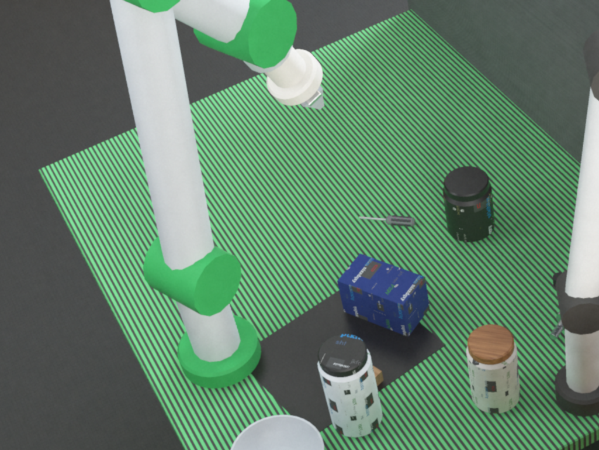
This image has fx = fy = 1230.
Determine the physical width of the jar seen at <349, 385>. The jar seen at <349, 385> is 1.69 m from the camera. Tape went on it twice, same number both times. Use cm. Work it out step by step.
Depth = 169.0 cm (as stated)
Edges: (324, 391), (374, 379)
Span in pixels = sqrt((374 - 324)^2 + (391 - 379)^2) = 51 px
True span = depth * span in pixels / focal length = 169.0 * 51 / 1230 = 7.0 cm
